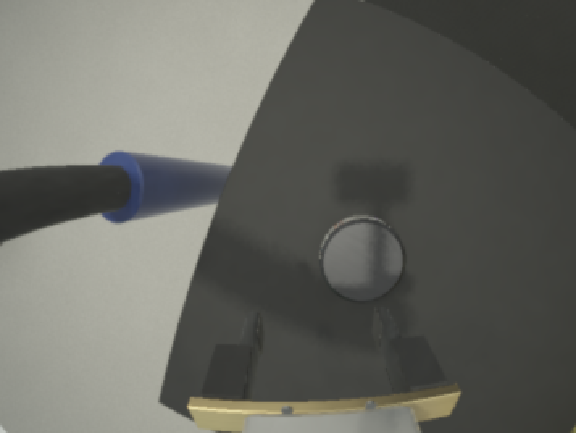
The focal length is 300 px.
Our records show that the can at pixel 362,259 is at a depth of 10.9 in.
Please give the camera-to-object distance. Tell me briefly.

The range from the camera to the can at pixel 362,259 is 10.9 in.

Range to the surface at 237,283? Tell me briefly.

The depth of the surface at 237,283 is 13.3 in.

